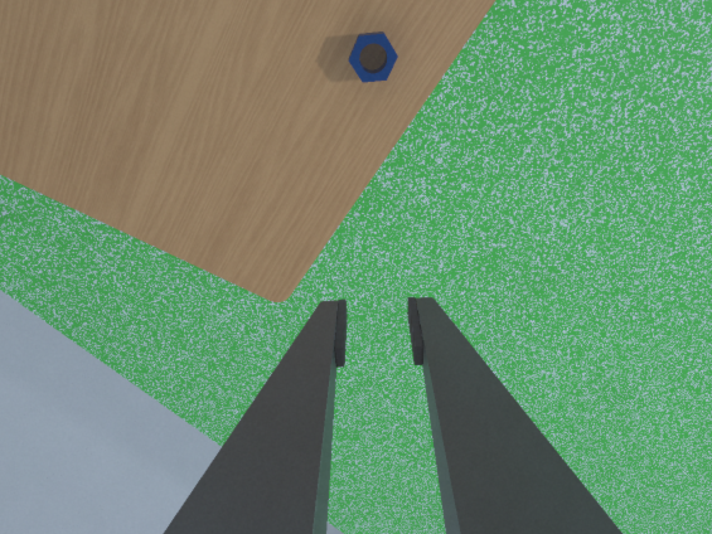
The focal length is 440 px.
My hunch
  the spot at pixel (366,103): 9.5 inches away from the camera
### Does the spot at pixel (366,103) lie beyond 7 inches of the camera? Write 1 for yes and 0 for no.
1

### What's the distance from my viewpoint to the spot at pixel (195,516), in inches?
about 2.7 inches

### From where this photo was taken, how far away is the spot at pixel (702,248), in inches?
about 10.3 inches

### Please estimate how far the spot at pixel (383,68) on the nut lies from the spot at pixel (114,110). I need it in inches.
about 5.3 inches

